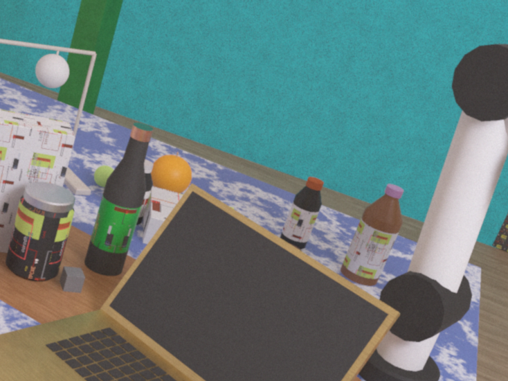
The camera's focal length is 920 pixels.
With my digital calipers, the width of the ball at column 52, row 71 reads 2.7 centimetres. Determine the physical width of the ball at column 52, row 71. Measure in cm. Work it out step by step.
Real size ≈ 2.7 cm (given)
Answer: 2.7 cm
